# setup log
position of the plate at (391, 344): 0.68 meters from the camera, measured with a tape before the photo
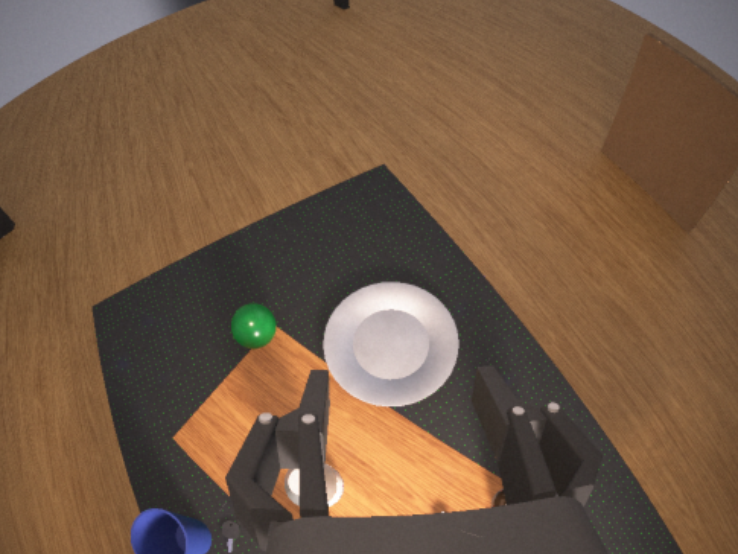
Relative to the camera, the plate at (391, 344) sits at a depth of 0.68 meters.
